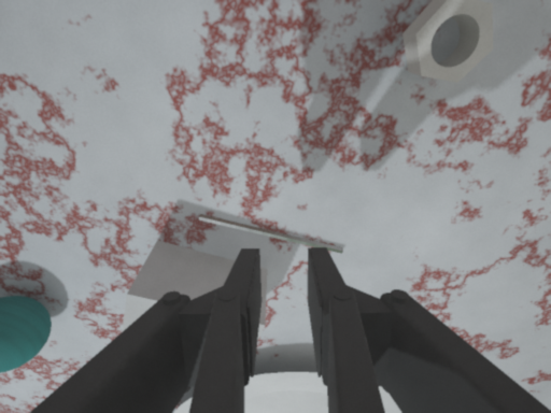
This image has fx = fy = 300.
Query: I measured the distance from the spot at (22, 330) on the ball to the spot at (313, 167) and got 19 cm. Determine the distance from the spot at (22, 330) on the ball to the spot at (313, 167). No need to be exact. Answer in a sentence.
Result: No need to estimate: it's 19 cm.
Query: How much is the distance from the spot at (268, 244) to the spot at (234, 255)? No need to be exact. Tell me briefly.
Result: 2 cm
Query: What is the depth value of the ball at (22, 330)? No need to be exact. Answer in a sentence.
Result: It's 17 cm away.
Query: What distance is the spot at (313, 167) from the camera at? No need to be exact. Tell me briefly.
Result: 15 cm from the camera.
